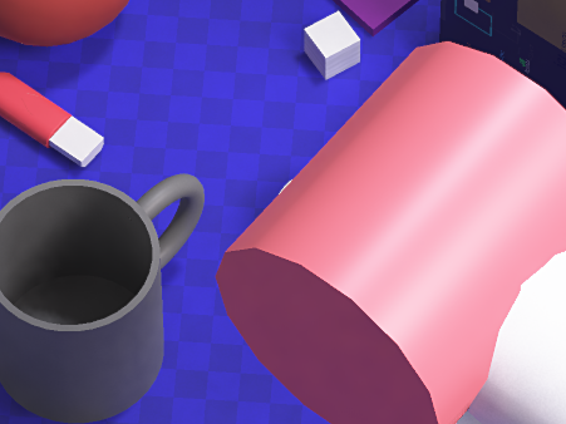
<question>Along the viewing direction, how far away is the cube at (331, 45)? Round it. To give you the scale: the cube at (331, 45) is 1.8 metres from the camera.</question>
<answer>1.8 metres</answer>
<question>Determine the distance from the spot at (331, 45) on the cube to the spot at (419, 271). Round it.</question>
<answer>about 0.3 metres</answer>
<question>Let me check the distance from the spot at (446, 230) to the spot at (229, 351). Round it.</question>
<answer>about 0.3 metres</answer>
